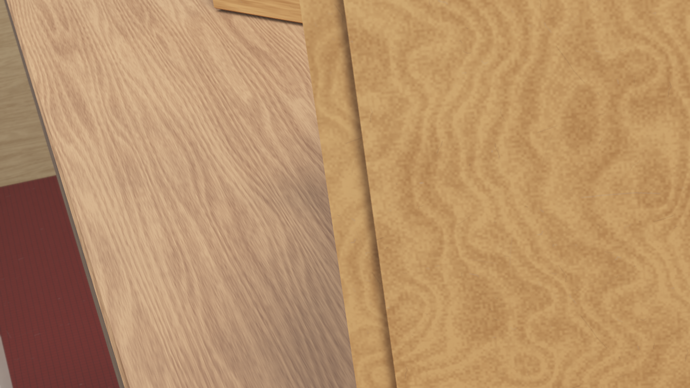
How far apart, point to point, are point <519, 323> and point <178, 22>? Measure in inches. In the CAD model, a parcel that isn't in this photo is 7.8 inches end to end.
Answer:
27.2 inches.
